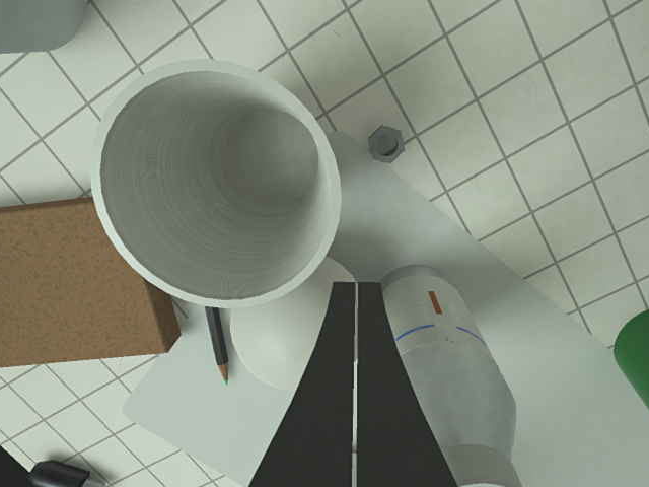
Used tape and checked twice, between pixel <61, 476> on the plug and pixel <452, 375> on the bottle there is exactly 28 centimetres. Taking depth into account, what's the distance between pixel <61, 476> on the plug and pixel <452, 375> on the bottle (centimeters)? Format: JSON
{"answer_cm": 28}
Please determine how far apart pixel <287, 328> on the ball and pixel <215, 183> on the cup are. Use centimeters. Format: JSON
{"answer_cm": 7.8}
